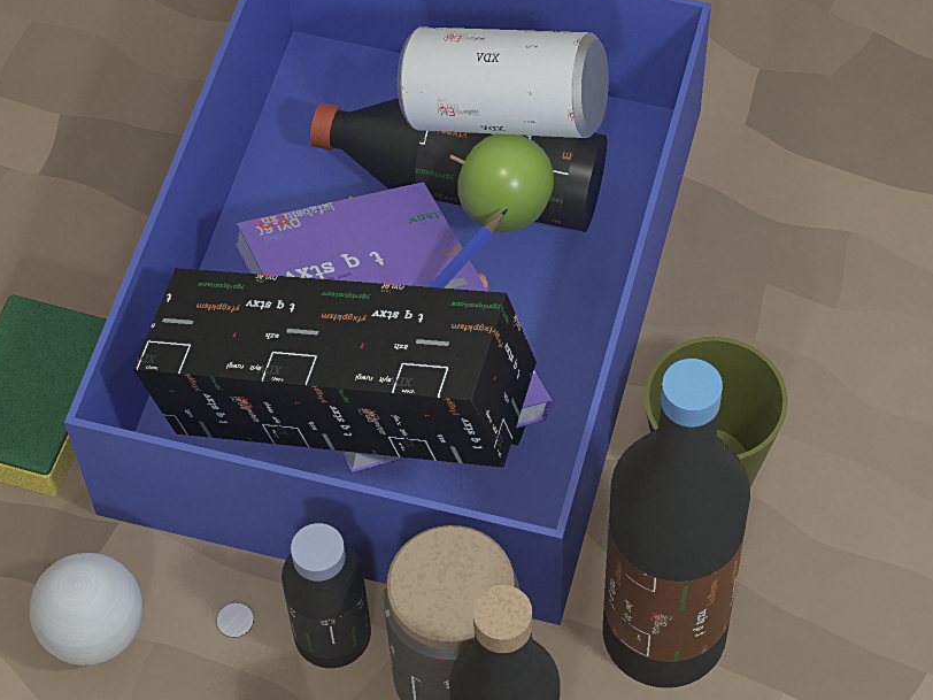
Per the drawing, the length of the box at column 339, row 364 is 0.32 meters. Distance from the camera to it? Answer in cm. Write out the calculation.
Physical size = 32.0 cm (your figure)
Edge pixels: (144, 344), (529, 382)
Apparent size = sqrt((529 - 144)**2 + (382 - 344)**2) = 387 px
Focal length ~ 2370 px
Distance = focal length * physical size / apparent size = 2370 * 32.0 / 387 = 196.0 cm
